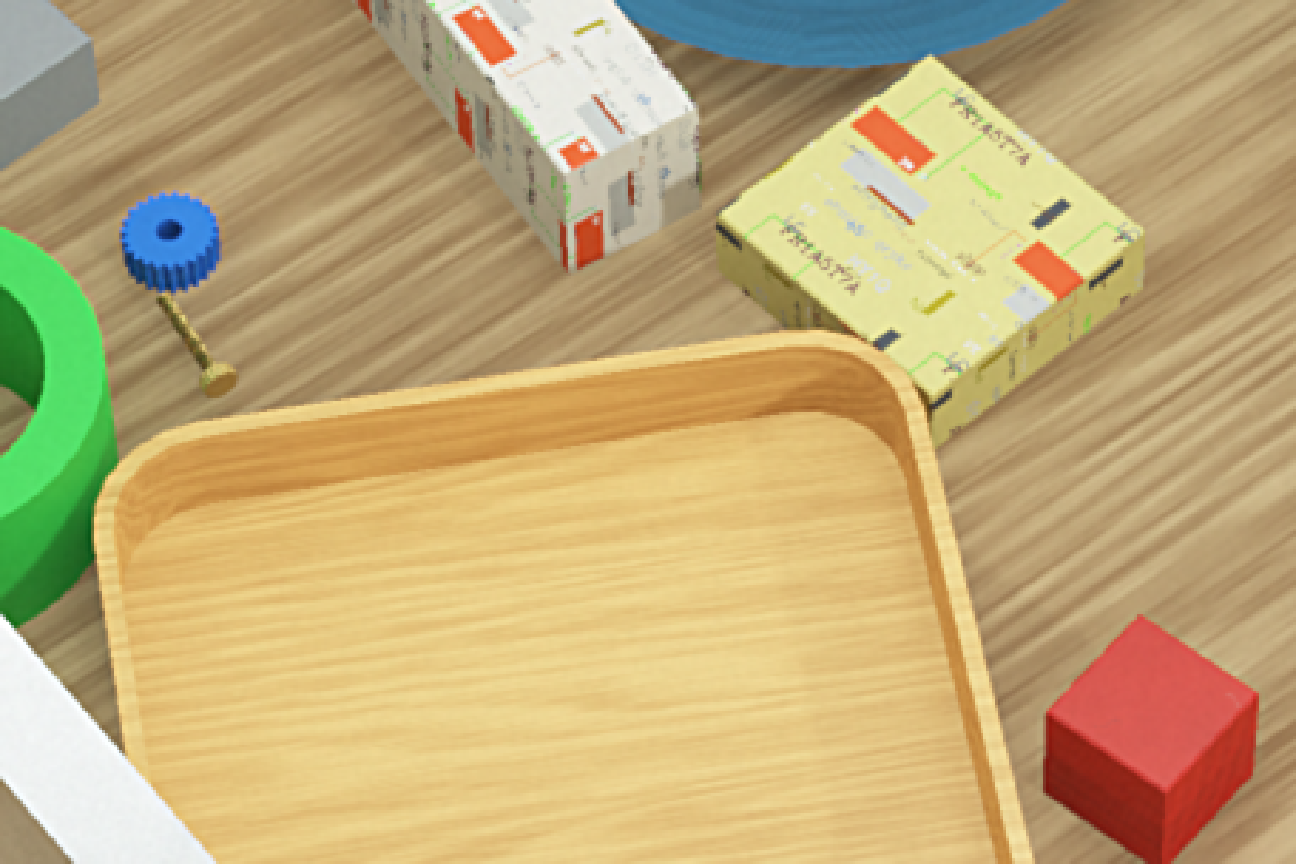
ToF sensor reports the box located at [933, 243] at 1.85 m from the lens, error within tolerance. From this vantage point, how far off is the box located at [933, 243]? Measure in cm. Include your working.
Distance ≈ 185.0 cm (as stated)
There's nothing to calculate: the depth is 185.0 cm.
